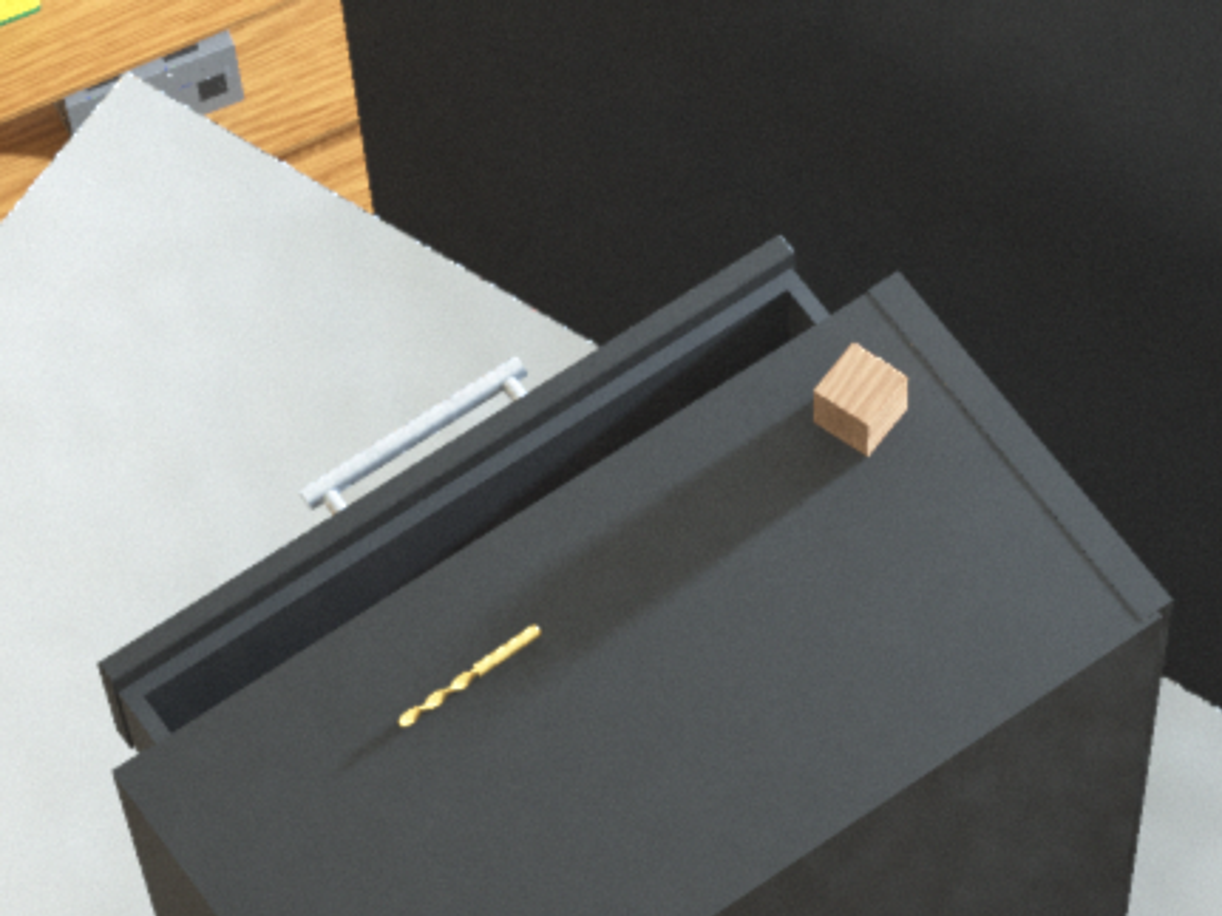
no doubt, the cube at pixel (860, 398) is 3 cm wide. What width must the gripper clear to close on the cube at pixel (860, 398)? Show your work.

Actual size = 3.0 cm (as stated)
Answer: 3.0 cm
